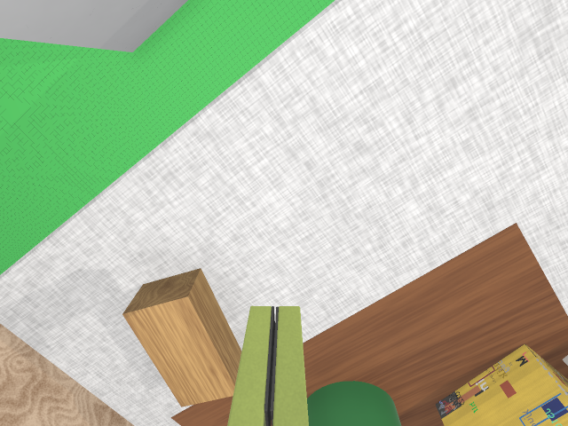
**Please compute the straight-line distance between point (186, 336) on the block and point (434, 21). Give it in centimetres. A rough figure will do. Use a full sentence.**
The segment joining point (186, 336) on the block and point (434, 21) has a length of 22 cm.

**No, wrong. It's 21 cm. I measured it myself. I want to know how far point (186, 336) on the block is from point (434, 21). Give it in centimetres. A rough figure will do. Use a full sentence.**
Between point (186, 336) on the block and point (434, 21), the distance is 21 cm.

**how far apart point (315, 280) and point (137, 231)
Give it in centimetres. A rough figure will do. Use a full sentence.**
The distance from point (315, 280) to point (137, 231) is 11 cm.

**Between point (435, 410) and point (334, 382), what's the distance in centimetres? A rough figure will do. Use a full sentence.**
A string stretched from point (435, 410) to point (334, 382) would measure 8 cm.

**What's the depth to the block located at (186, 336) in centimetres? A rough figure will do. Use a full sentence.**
Seen from the camera, the block located at (186, 336) lies at a depth of 20 cm.

